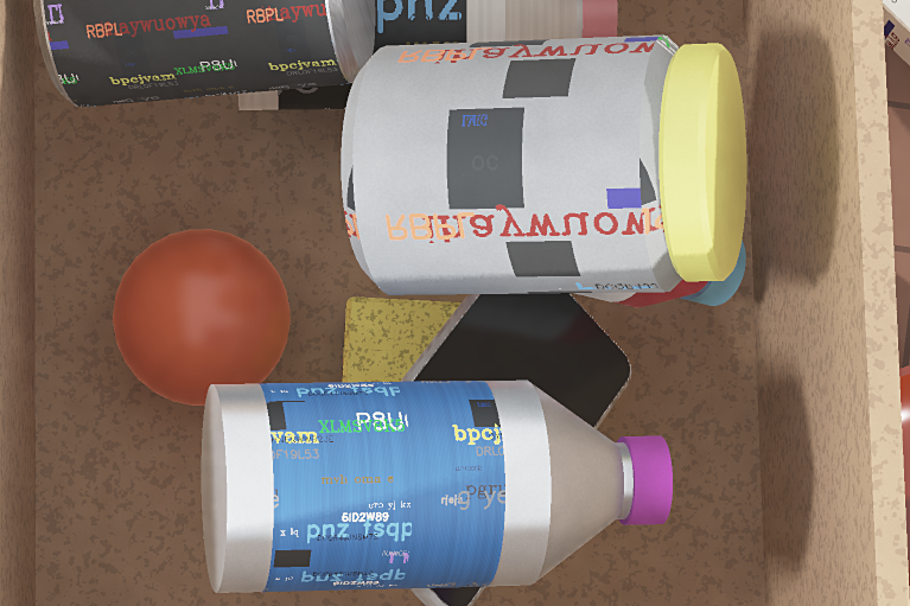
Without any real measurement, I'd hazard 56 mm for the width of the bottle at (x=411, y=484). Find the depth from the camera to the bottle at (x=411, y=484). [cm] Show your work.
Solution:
Actual span ≈ 6.8 cm
Edge pixels: (435, 381), (439, 587)
Span in pixels = √((439 - 435)² + (587 - 381)²) = 206 px
Focal length ≈ 2930 px
Depth = focal length · actual span / span in pixels = 2930 · 6.8 / 206 = 96.7 cm
